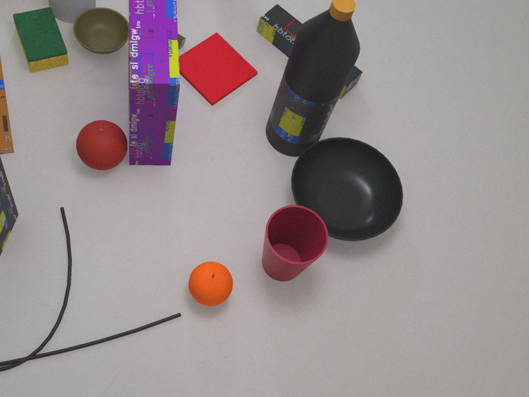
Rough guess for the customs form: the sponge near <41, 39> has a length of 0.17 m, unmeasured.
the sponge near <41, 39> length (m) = 0.099
